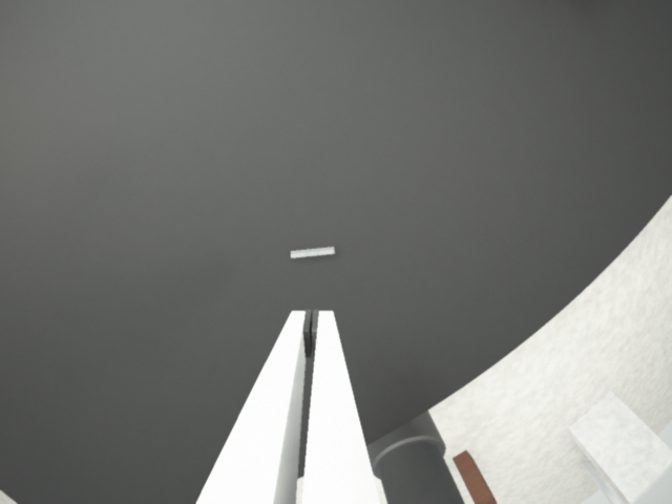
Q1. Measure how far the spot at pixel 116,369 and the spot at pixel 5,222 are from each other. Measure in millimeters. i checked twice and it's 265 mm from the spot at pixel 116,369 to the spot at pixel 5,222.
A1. 265 mm

